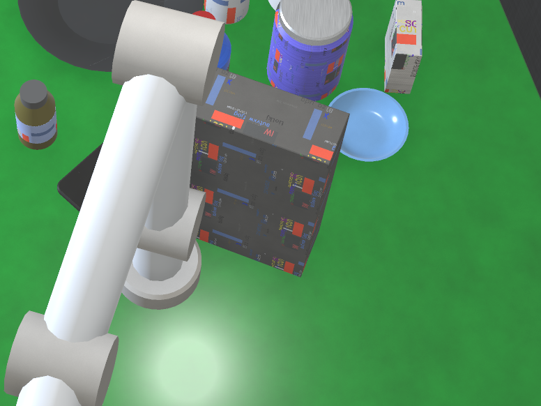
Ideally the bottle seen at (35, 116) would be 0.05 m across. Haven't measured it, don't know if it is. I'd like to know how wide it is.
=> about 0.04 m
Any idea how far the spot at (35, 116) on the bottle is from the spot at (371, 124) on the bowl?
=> about 0.38 m
